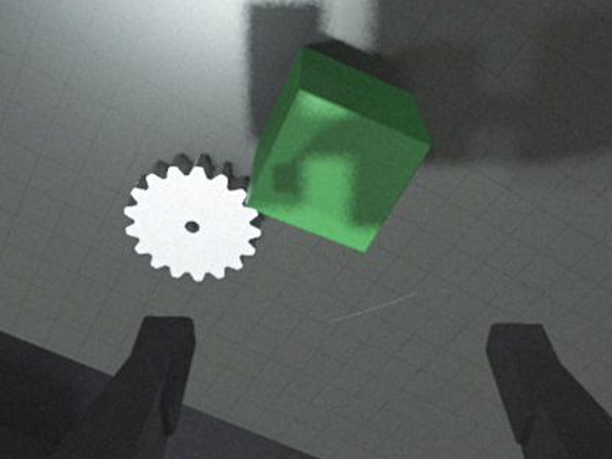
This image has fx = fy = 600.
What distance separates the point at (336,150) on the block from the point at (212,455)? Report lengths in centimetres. 159.5
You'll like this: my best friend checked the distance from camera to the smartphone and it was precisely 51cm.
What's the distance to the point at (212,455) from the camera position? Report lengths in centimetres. 161.3
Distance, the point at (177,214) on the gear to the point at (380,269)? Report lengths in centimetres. 8.6
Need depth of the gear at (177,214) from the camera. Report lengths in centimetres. 22.2
